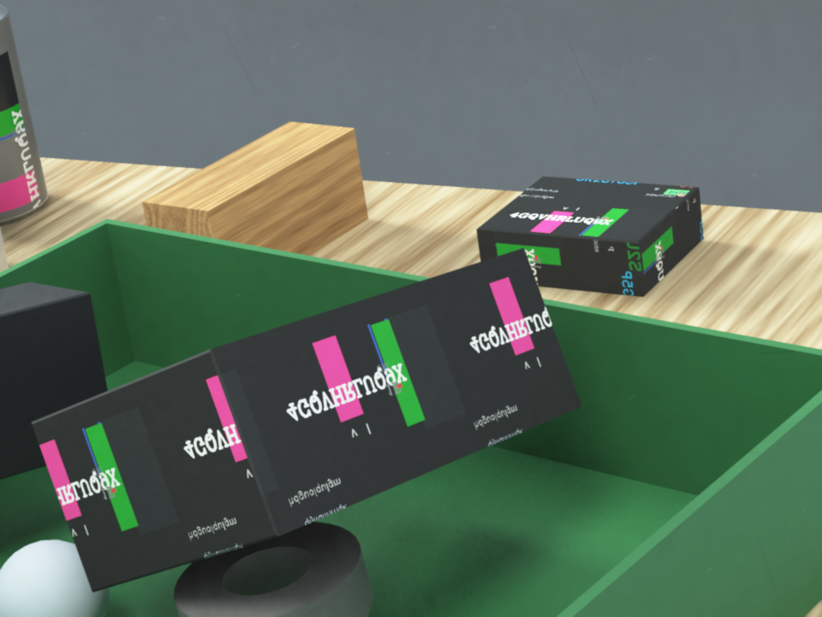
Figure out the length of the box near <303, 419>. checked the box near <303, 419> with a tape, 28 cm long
28 cm
